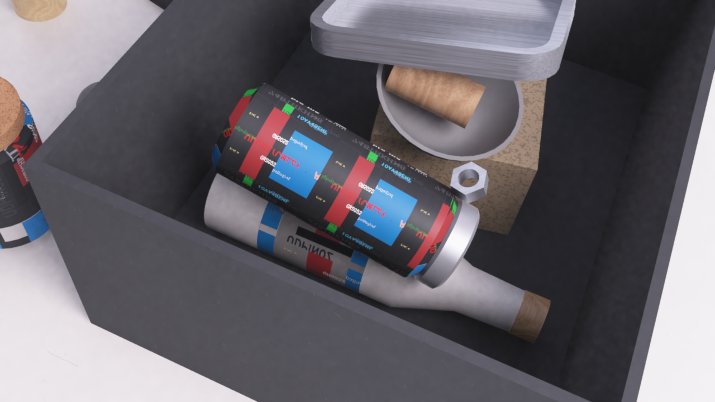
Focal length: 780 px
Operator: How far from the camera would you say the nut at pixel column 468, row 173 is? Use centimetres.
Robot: Roughly 45.1 cm.
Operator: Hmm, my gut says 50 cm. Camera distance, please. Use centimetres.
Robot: 45.1 cm, roughly.
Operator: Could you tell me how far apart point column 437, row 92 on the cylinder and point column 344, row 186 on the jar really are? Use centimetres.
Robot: They're about 9.4 cm apart.
